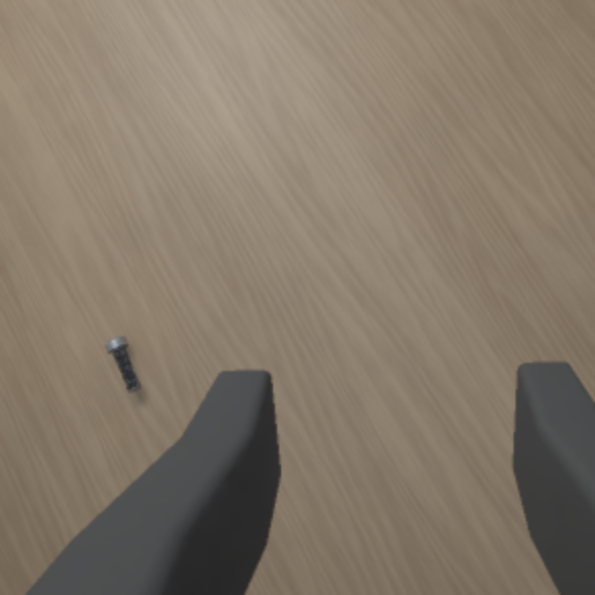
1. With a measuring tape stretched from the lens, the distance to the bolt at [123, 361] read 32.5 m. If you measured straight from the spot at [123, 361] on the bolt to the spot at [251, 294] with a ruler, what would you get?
6.1 cm.
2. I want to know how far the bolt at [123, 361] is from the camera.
Roughly 32.5 cm. The 32.5 m figure must have the wrong number or unit.
